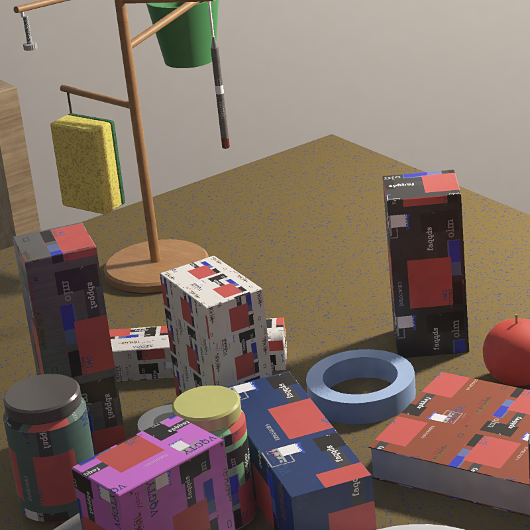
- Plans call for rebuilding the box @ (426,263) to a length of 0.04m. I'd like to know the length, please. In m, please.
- around 0.19m
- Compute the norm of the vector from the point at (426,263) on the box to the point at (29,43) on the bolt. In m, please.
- around 0.47m
